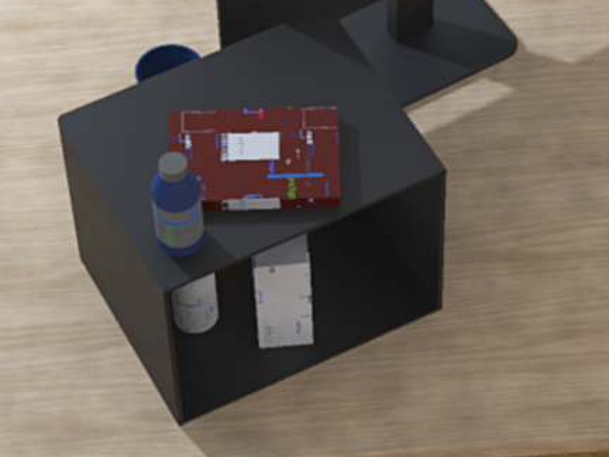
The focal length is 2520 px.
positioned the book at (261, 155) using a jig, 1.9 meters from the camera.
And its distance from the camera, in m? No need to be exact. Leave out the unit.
1.9
